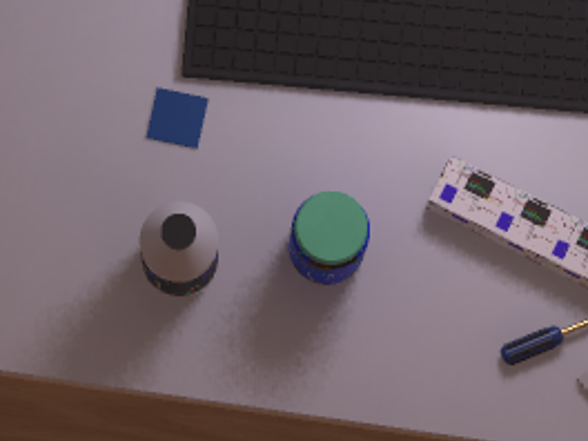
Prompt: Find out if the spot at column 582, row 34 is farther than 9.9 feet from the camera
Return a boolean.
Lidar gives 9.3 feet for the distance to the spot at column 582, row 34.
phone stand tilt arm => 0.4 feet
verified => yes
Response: false

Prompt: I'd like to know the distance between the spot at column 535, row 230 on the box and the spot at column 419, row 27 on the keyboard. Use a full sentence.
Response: In the real scene, the spot at column 535, row 230 on the box and the spot at column 419, row 27 on the keyboard are separated by 0.7 feet, point to point.

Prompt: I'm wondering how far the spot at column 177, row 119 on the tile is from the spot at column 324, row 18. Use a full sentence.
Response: The vector from the spot at column 177, row 119 on the tile to the spot at column 324, row 18 has a length of 0.5 feet.

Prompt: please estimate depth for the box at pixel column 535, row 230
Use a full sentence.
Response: In camera coordinates, the box at pixel column 535, row 230 has a depth of 9.1 feet.

